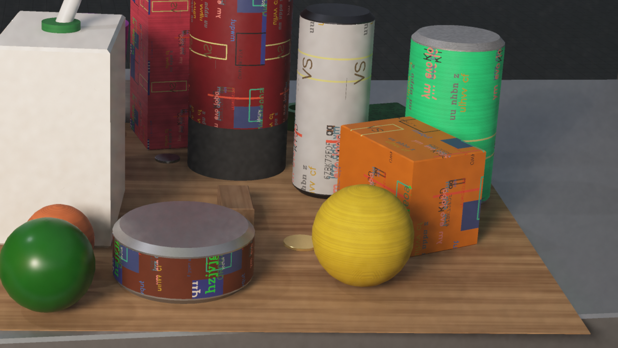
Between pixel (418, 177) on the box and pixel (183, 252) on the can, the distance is 17 centimetres.
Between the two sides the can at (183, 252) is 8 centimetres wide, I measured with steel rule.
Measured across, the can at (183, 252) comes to 8 centimetres.
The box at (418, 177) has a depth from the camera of 76 centimetres.
